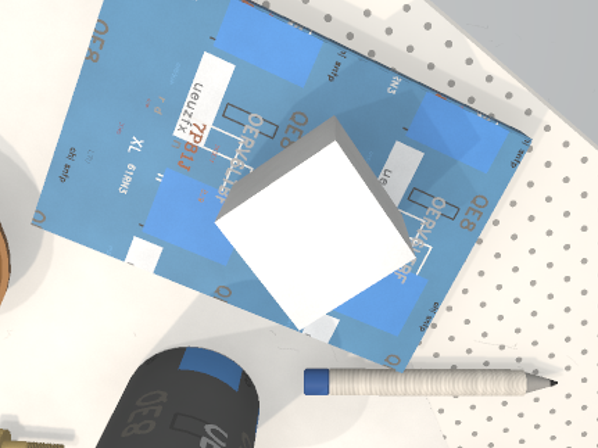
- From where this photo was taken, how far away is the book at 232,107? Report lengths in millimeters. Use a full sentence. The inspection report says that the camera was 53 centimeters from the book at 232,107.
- The scene depth at the book at 232,107 is 530 millimetres.
